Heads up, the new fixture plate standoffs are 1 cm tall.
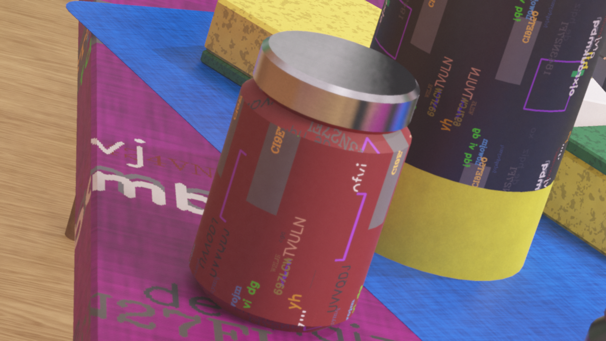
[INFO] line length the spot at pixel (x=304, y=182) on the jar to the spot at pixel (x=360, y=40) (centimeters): 27
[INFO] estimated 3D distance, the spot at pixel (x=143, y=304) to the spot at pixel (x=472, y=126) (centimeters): 16
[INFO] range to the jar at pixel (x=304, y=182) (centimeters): 78
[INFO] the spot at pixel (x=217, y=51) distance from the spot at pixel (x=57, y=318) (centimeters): 148
